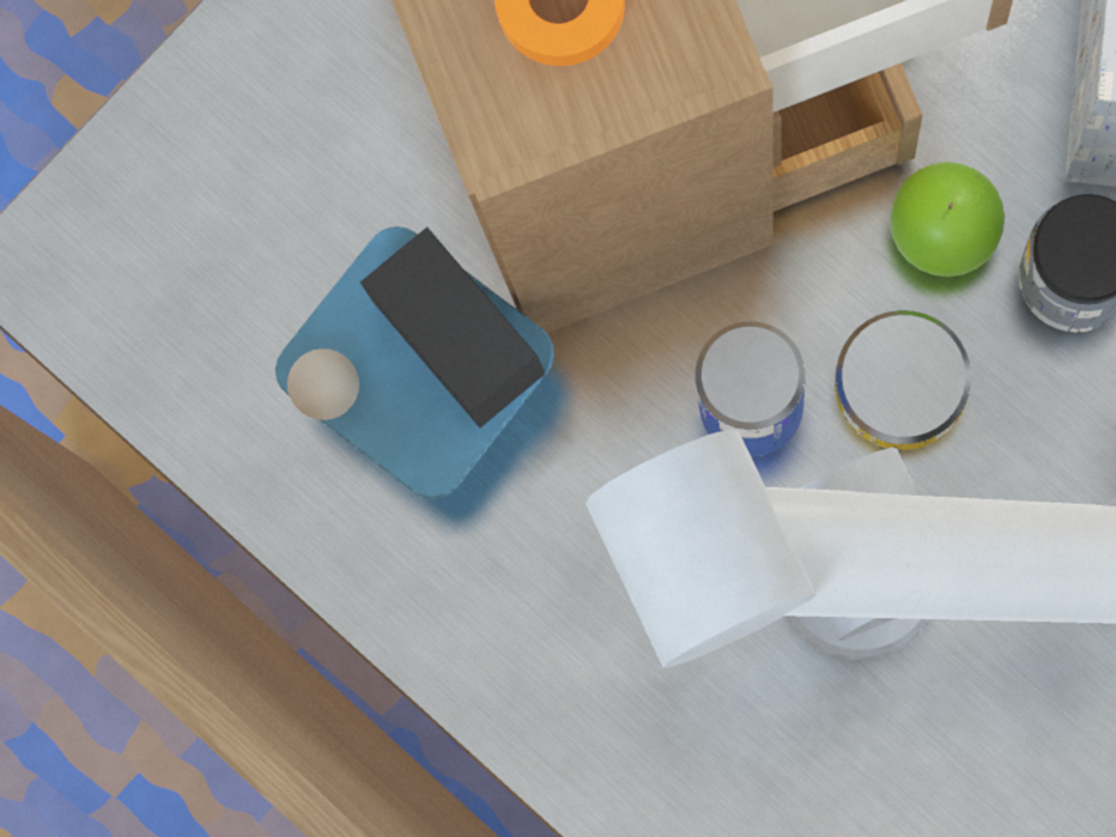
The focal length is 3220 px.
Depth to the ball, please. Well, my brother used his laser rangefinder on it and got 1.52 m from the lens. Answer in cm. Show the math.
Depth = 152.0 cm (given)
Answer: 152.0 cm
